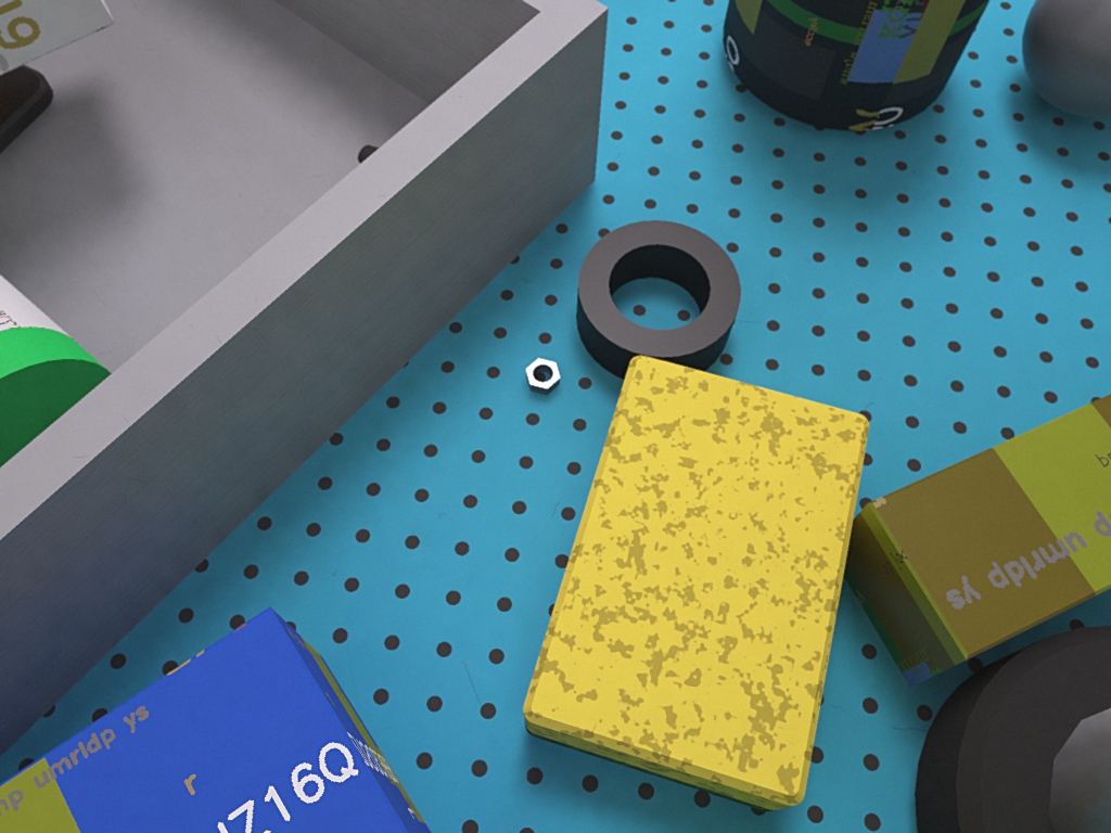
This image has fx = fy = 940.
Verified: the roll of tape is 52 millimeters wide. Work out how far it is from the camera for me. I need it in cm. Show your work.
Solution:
Actual size ≈ 5.2 cm (from the question)
Edge pixels: (577, 305), (740, 289)
Apparent size = √((740 - 577)² + (305 - 289)²) = 164 px
Depth = focal length · actual size / apparent size = 940 · 5.2 / 164 = 29.8 cm
